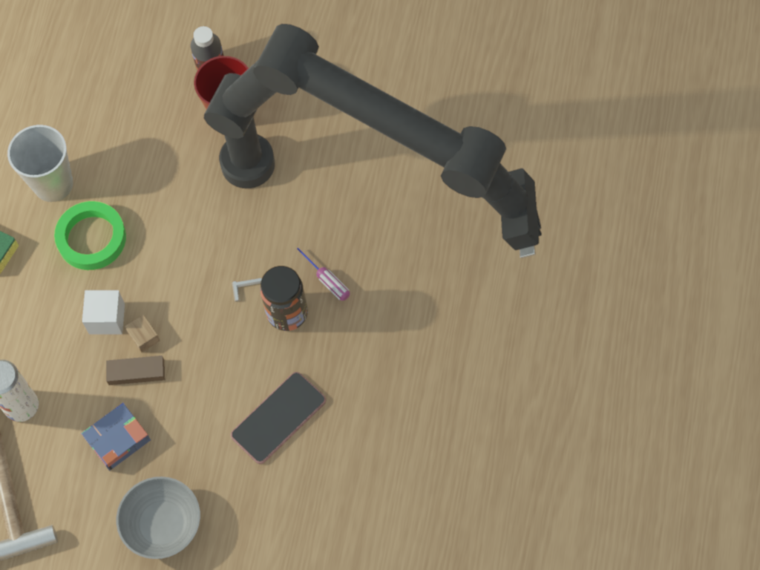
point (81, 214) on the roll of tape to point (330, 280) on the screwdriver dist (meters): 0.41
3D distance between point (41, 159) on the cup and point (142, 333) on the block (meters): 0.35
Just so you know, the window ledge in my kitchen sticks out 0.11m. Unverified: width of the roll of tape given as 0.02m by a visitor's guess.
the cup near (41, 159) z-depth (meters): 2.57
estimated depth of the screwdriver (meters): 2.48
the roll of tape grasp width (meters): 0.11
